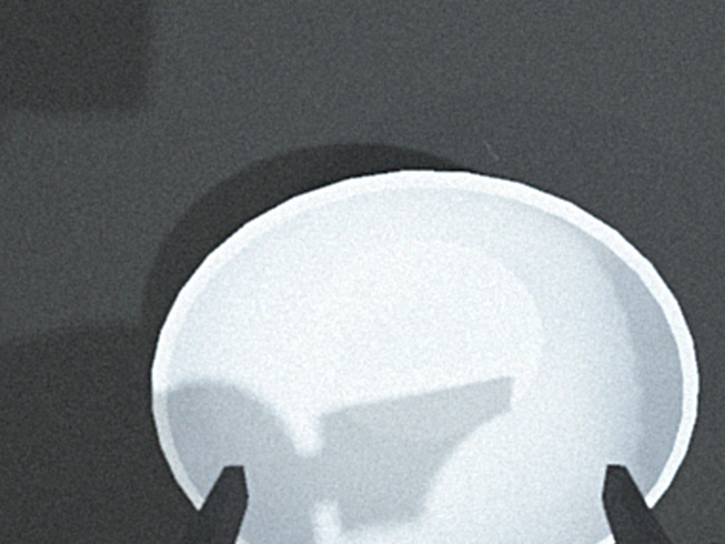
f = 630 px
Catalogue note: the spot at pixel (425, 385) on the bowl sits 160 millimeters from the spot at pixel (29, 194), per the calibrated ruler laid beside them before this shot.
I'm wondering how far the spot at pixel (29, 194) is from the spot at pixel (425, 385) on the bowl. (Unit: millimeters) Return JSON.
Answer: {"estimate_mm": 160}
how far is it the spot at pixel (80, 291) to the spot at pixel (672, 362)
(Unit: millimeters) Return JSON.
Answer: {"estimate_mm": 214}
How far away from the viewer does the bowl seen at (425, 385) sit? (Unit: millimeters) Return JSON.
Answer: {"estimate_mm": 253}
